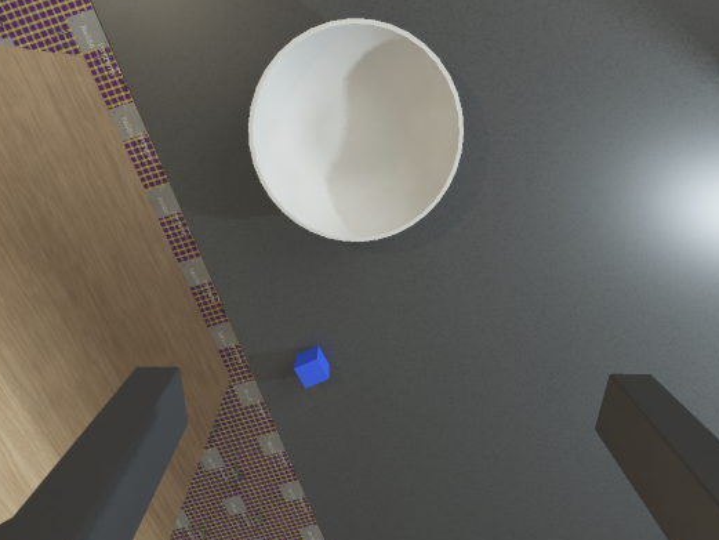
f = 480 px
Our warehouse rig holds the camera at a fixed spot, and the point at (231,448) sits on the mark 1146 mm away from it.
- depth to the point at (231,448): 1146 mm.
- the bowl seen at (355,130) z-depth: 309 mm.
